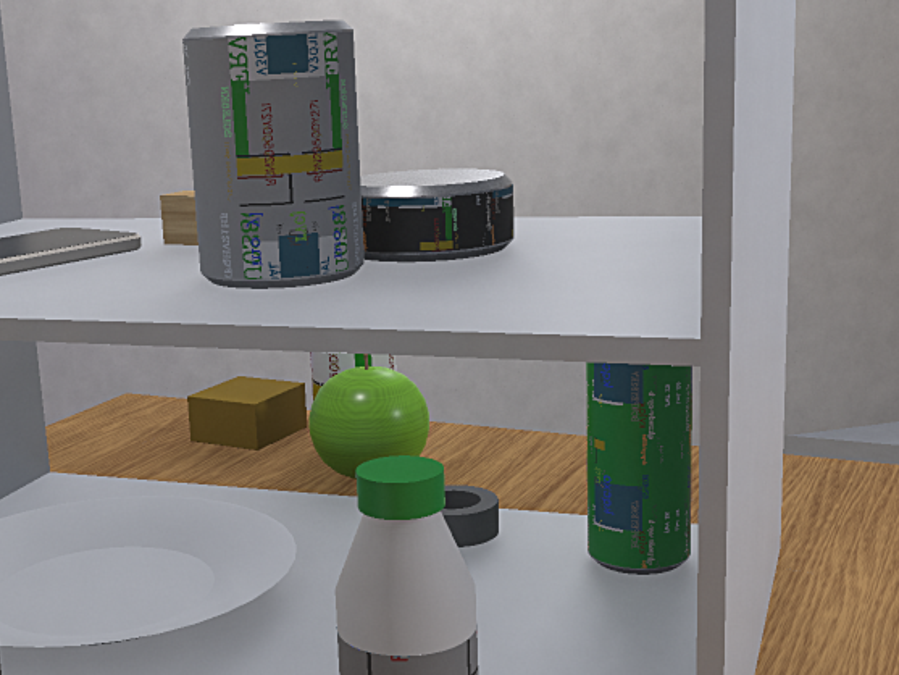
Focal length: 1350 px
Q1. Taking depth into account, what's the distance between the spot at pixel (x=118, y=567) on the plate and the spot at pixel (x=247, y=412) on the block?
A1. 25.9 centimetres

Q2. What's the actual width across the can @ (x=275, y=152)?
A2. 7.1 centimetres

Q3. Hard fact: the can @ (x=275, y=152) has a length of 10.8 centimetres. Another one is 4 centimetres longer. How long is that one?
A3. 14.8 centimetres

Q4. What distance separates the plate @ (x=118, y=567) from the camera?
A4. 73.8 centimetres

